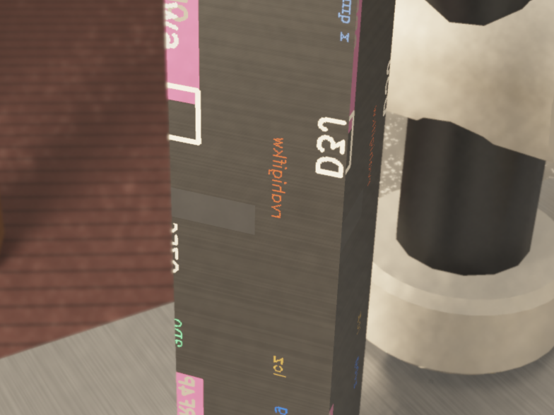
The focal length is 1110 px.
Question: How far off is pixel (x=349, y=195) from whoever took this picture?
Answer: ~10.7 inches

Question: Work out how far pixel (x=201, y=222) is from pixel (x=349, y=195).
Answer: ~1.6 inches

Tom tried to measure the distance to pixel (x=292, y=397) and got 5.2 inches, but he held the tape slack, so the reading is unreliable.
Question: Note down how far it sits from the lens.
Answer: ~12 inches

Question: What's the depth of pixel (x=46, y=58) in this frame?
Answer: ~106.8 inches

